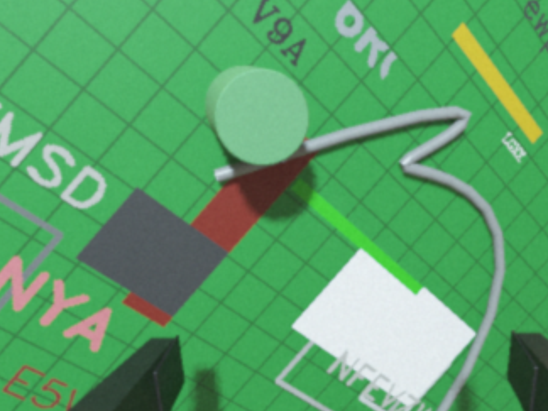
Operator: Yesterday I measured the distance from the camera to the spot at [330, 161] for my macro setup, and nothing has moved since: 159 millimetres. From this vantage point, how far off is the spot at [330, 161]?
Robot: 159 millimetres.
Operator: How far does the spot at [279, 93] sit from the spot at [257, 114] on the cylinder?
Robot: 7 millimetres.
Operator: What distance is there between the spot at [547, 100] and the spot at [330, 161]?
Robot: 83 millimetres.
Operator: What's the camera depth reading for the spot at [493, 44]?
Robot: 159 millimetres.
